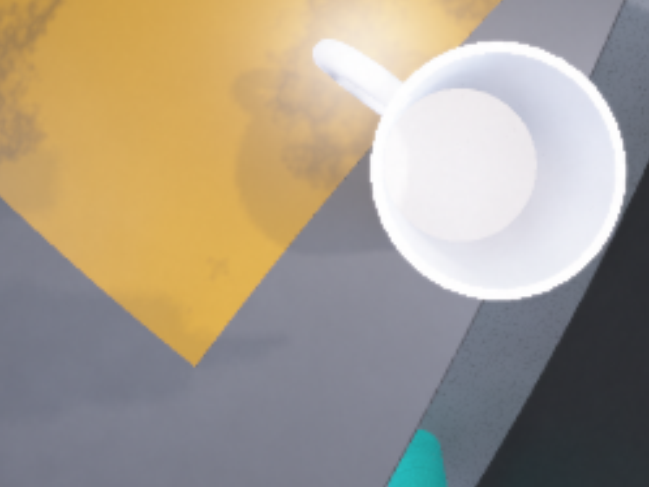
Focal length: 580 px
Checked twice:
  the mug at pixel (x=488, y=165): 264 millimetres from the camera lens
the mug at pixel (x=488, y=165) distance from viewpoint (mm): 264
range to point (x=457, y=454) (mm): 926
